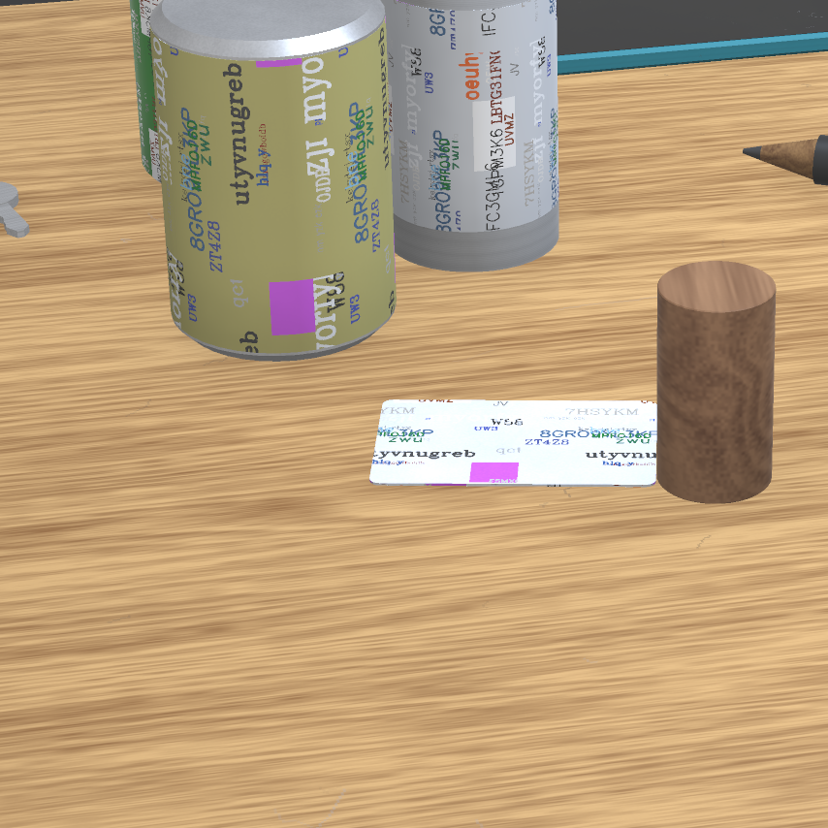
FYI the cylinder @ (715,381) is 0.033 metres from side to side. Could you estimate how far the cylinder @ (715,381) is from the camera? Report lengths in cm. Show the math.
True size = 3.3 cm (from the question)
Endpoints: (658, 382), (773, 382)
Apparent size = 773 − 658 = 115 px
Focal length ≈ 3270 px
Depth = focal length × true size / apparent size = 3270 × 3.3 / 115 = 93.8 cm
